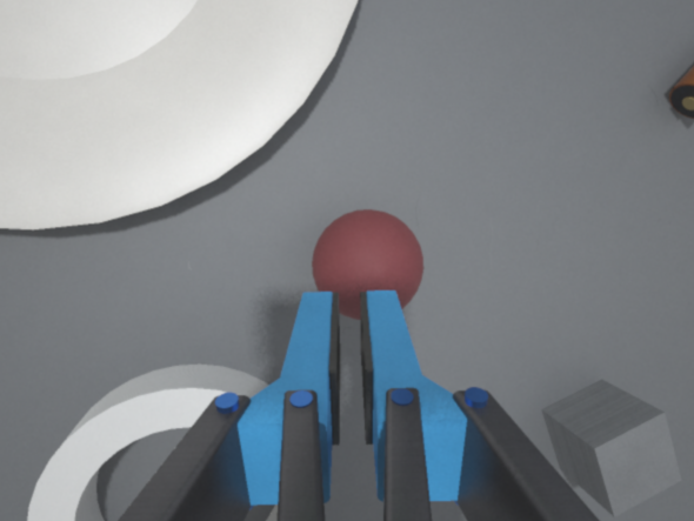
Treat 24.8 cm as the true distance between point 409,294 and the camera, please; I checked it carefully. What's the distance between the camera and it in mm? 248 mm
